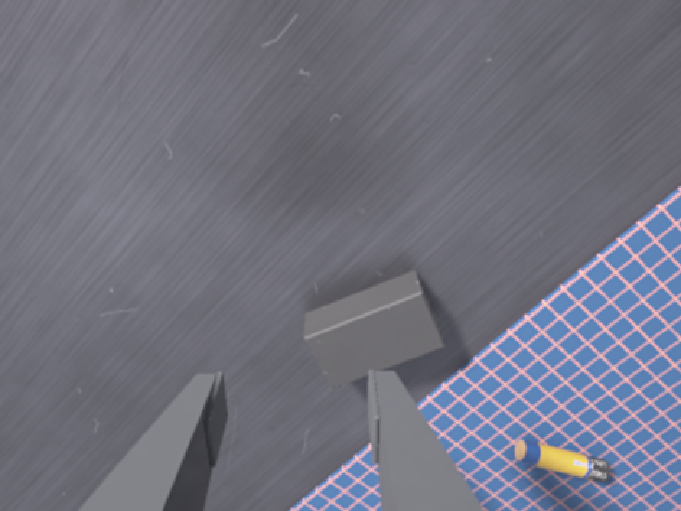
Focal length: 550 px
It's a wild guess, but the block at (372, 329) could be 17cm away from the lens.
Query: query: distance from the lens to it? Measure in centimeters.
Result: Roughly 21.7 cm.
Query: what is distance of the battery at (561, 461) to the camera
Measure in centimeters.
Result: It's 25.7 cm away.
